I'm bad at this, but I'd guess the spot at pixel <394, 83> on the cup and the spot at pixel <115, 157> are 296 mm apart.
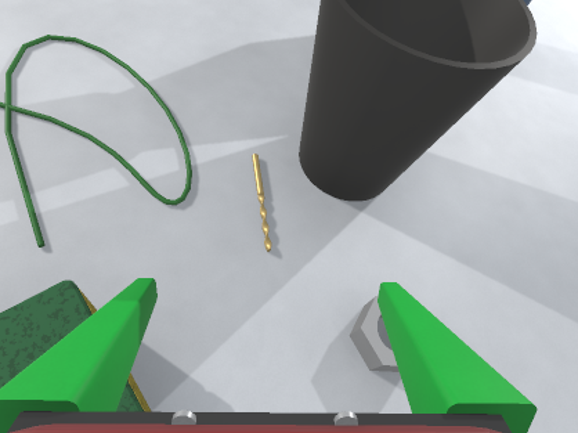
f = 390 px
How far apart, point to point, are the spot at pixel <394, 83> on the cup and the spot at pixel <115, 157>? Roughly 158 mm
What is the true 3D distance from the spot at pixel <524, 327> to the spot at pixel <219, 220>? Roughly 180 mm
